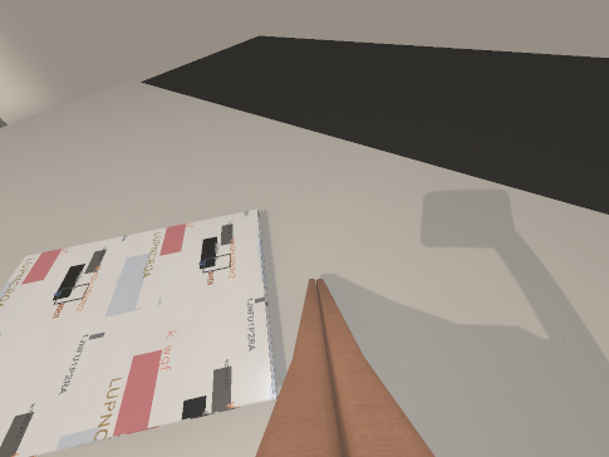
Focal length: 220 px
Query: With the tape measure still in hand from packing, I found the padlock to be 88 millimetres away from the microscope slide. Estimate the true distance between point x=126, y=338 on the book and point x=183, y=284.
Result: ~40 millimetres
